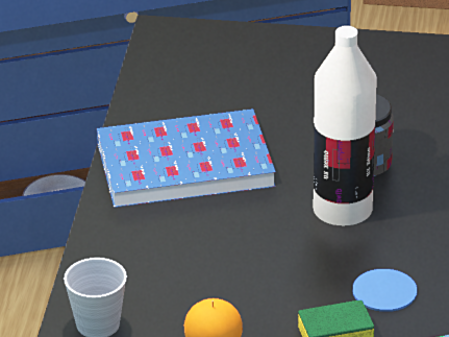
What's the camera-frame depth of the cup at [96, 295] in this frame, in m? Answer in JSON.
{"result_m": 3.28}
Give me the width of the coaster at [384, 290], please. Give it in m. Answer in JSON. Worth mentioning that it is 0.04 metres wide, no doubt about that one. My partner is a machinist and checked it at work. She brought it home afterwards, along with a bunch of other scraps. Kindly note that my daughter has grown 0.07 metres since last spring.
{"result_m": 0.04}
